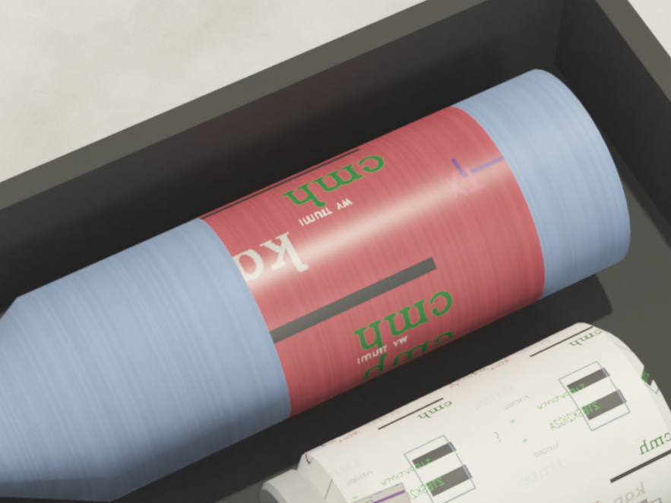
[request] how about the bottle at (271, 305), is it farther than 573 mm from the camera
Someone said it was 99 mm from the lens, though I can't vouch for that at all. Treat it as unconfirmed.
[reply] yes
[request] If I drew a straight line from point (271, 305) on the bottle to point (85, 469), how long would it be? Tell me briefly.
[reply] My estimate is 94 mm.
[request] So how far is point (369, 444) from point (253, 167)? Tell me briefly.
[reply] It comes to 173 mm.
